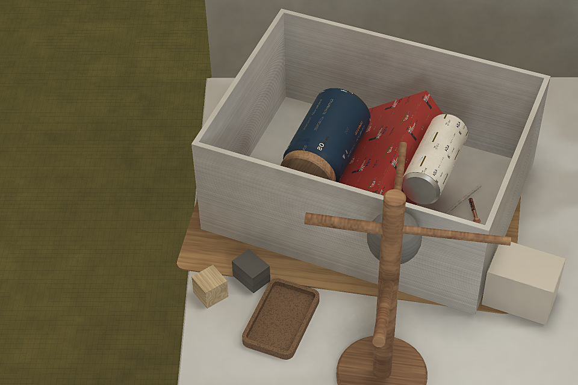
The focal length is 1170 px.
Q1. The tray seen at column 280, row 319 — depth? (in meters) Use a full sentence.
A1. The tray seen at column 280, row 319 is at a depth of 1.54 m.

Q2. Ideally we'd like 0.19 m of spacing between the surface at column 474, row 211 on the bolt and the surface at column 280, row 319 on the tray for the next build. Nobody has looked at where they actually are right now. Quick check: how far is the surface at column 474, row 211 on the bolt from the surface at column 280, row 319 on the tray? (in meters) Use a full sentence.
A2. The segment joining the surface at column 474, row 211 on the bolt and the surface at column 280, row 319 on the tray has a length of 0.32 m.

